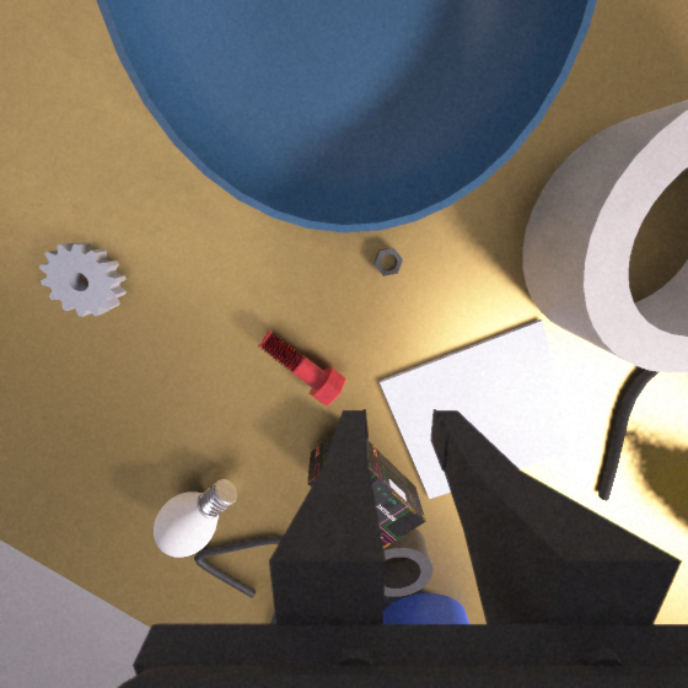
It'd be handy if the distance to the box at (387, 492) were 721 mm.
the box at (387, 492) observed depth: 198 mm
